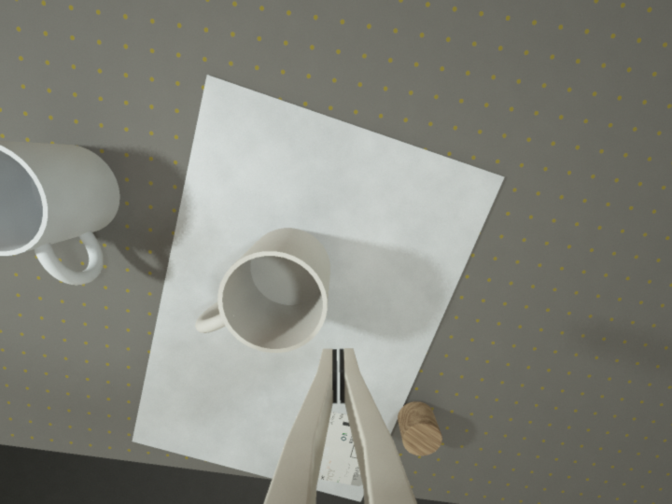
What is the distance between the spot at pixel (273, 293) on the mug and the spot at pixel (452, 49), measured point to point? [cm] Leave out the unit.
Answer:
24.6
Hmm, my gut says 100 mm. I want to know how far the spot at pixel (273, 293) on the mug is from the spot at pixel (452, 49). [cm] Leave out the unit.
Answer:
24.6
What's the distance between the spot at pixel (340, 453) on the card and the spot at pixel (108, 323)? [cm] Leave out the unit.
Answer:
26.4
